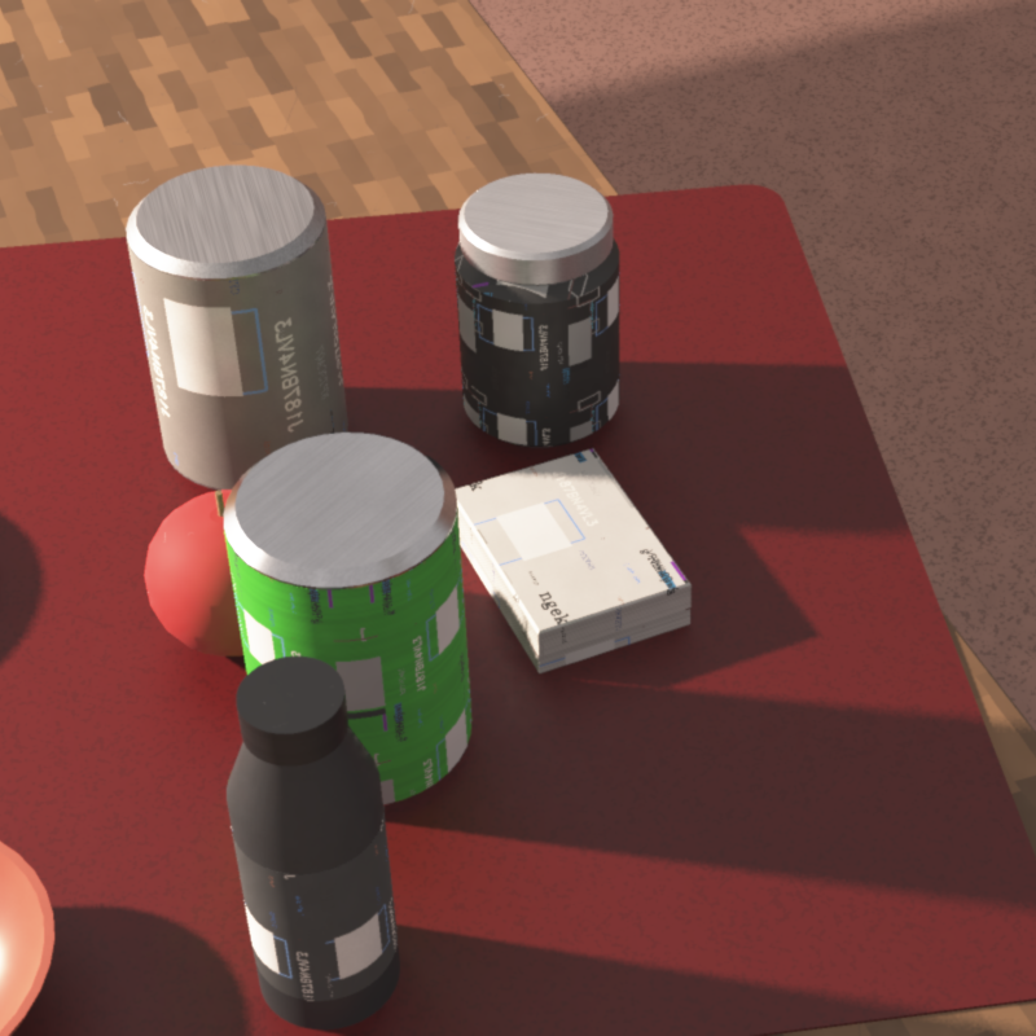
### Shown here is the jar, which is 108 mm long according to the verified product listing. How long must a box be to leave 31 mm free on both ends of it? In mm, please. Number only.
170

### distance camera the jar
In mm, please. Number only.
828

